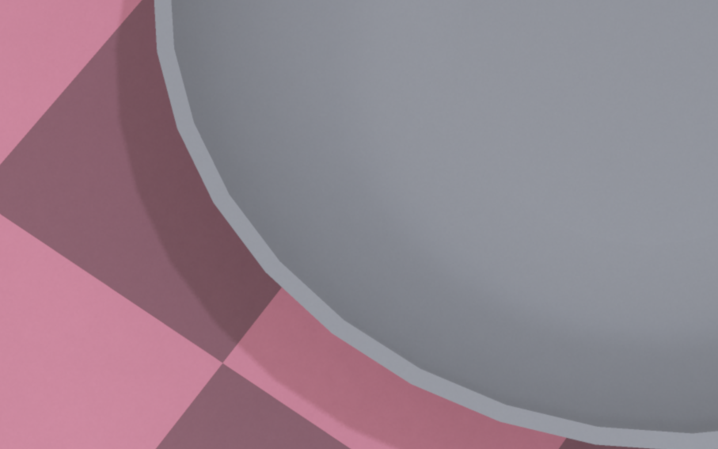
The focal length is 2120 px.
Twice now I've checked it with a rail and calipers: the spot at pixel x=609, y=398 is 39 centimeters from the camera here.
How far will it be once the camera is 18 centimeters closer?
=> 21 centimeters
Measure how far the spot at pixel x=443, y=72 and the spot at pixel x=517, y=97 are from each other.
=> about 1.6 centimeters
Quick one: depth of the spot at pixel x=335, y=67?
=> about 43.5 centimeters
